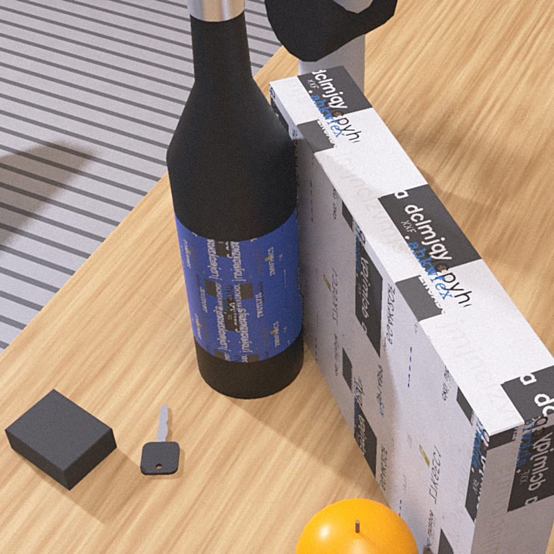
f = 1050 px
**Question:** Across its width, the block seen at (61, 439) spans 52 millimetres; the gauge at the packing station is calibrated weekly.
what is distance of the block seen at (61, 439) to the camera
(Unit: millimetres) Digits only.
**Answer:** 590

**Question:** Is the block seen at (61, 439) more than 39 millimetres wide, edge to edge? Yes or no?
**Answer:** yes

